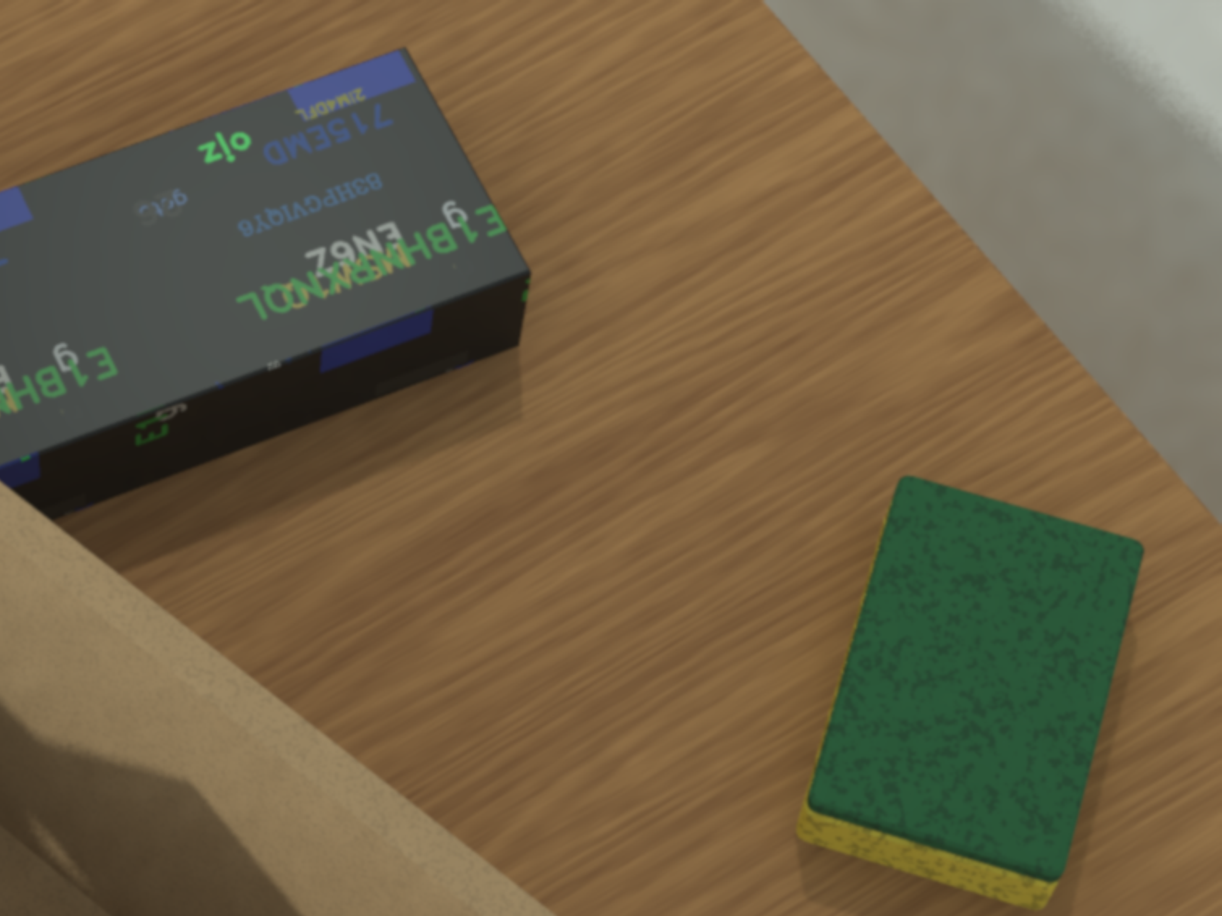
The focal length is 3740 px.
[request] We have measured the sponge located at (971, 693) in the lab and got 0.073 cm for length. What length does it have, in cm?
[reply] That 0.073 cm doesn't fit this picture. I'd estimate 10.3 cm.
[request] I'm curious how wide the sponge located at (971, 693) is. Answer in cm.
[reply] 6.6 cm
